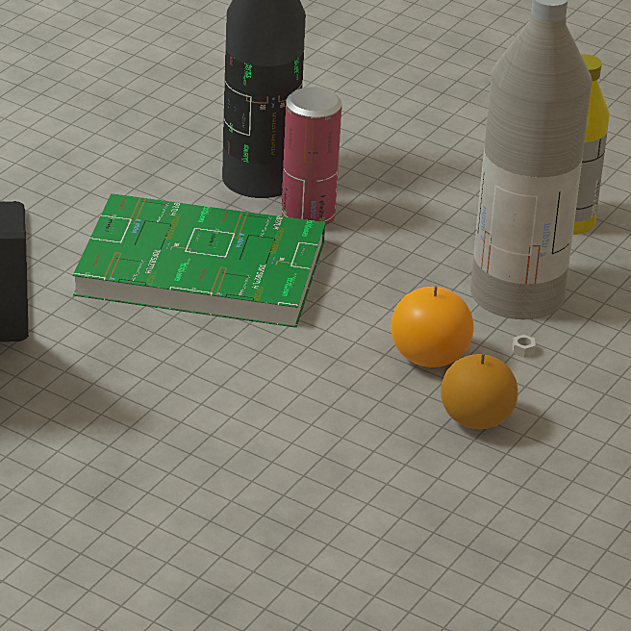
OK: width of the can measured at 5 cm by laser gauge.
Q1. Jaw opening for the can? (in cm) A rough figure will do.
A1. 5 cm.

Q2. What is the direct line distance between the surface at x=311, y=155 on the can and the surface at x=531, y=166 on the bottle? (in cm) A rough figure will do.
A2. 24 cm.

